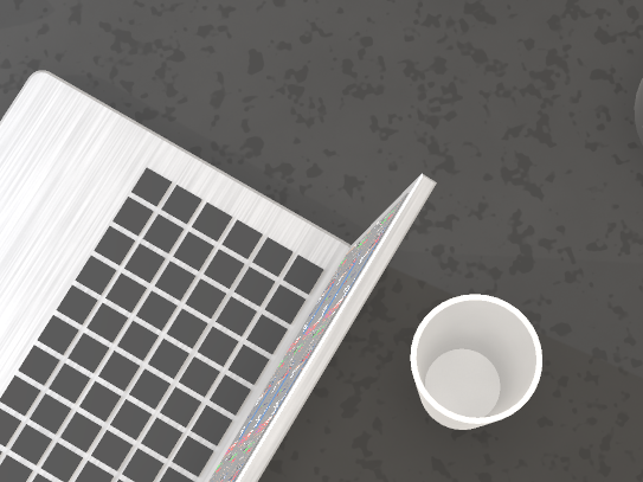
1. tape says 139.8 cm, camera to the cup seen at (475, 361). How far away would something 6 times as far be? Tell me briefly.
That would be 838.8 cm.
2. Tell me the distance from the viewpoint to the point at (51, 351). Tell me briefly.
The camera is 138.1 cm from the point at (51, 351).
